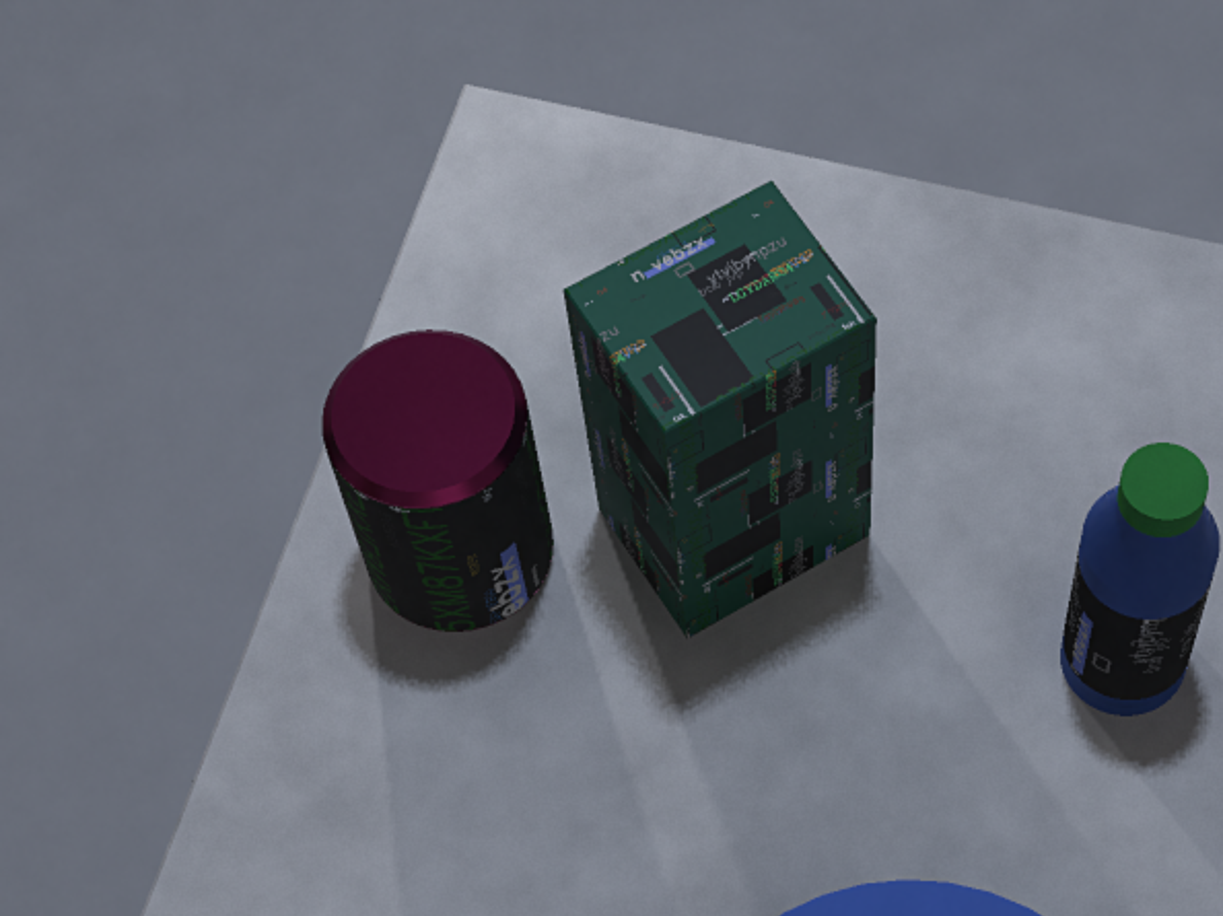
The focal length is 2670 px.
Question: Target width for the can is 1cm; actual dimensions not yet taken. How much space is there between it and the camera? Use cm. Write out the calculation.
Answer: Real size ≈ 7.1 cm
Edge pixels: (349, 511), (536, 448)
Size in the image = √((536 − 349)² + (511 − 448)²) = 197 px
Depth = focal length × real size ÷ size in the image = 2670 × 7.1 ÷ 197 = 96.2 cm
